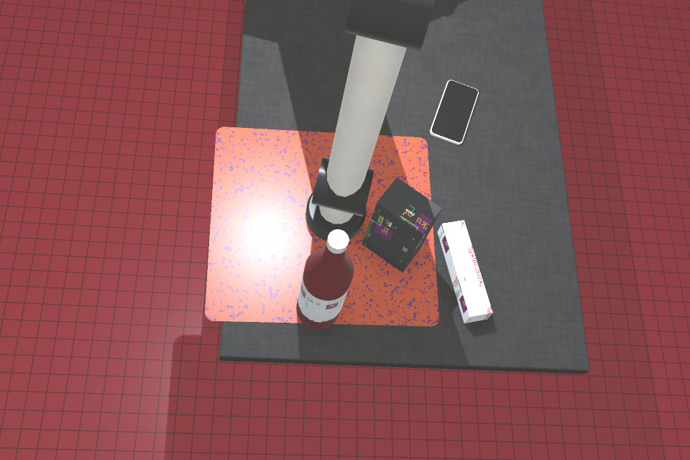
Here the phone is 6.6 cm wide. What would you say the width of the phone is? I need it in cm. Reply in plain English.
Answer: The stated value is 6.6 cm.
